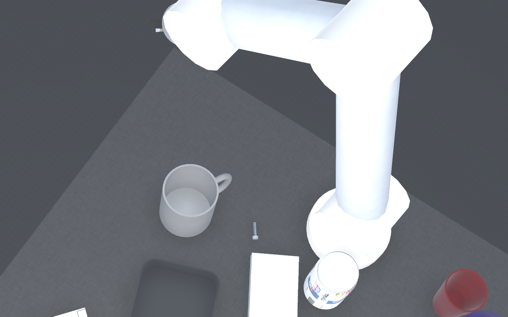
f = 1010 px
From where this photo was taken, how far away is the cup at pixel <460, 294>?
roughly 1.67 m

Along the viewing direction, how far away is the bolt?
roughly 1.68 m

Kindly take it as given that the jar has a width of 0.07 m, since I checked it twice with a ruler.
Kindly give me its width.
0.07 m

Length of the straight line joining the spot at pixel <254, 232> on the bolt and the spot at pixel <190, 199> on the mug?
roughly 0.13 m

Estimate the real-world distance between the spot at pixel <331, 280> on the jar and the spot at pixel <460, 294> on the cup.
roughly 0.27 m

